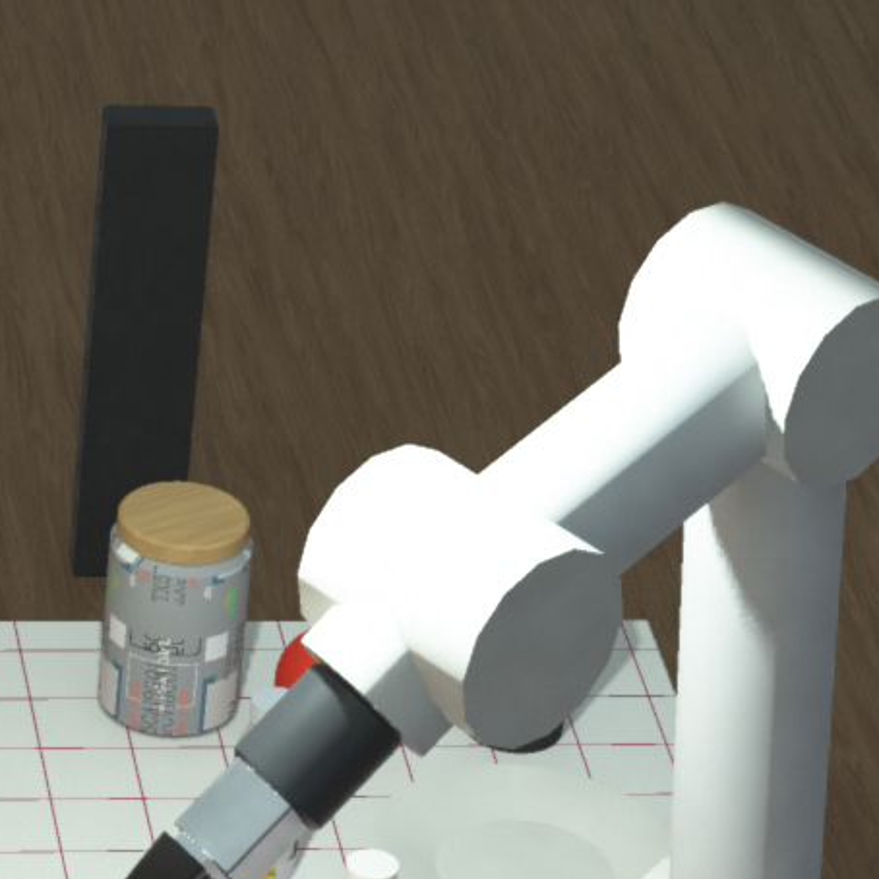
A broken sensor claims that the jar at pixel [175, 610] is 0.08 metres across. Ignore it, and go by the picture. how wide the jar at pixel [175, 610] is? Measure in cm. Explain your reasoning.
Distance from the camera ≈ 342.5 cm
Edges: (106, 603), (244, 616)
Size in the image = √((244 − 106)² + (616 − 603)²) = 139 px
Focal length ≈ 5530 px
True size = distance from the camera × size in the image ÷ focal length = 342.5 × 139 ÷ 5530 = 8.6 cm
